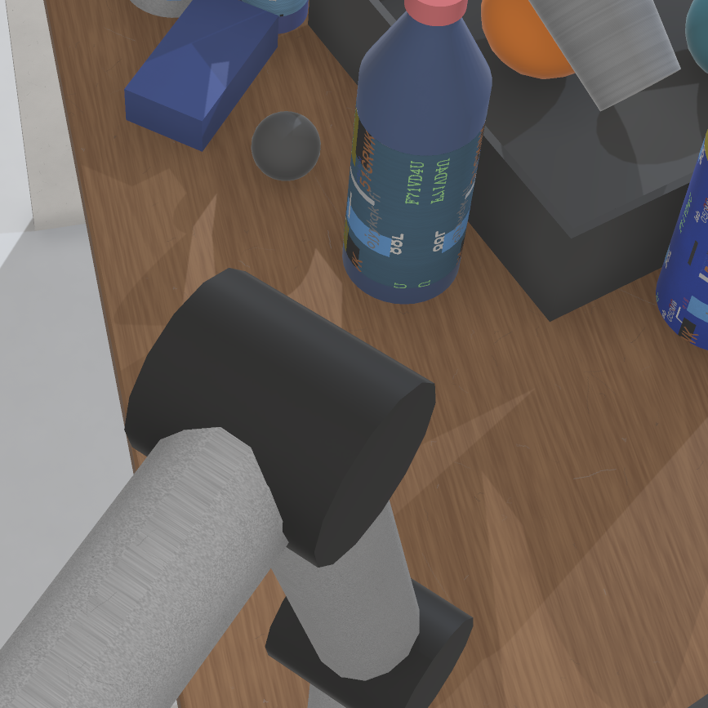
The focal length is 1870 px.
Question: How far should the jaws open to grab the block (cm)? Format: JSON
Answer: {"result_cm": 5.8}

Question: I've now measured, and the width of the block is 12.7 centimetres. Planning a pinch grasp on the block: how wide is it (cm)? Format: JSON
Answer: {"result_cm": 12.7}

